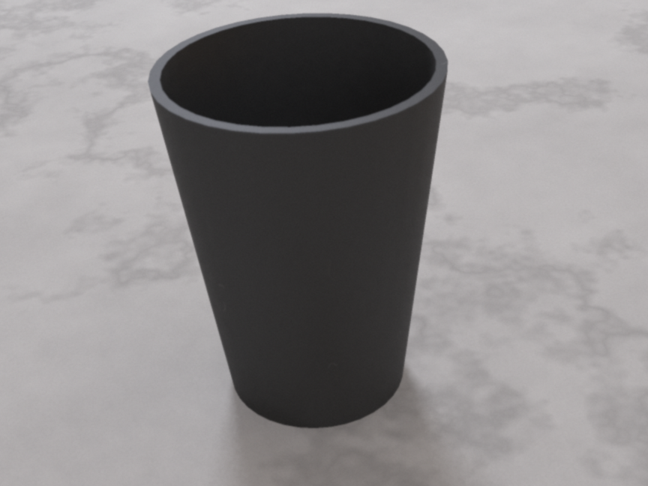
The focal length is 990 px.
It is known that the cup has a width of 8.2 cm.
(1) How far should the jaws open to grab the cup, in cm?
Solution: 8.2 cm.
